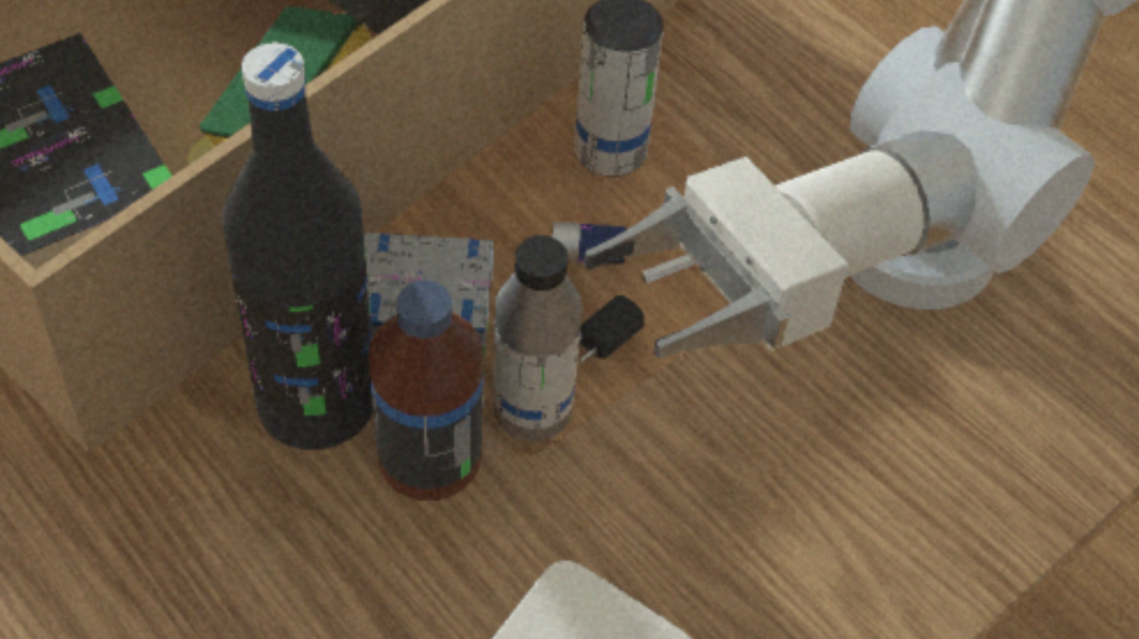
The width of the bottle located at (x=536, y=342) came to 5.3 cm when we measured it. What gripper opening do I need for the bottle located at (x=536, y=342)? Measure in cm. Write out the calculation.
Real size ≈ 5.3 cm (given)
No estimate is needed, so the answer is 5.3 cm.
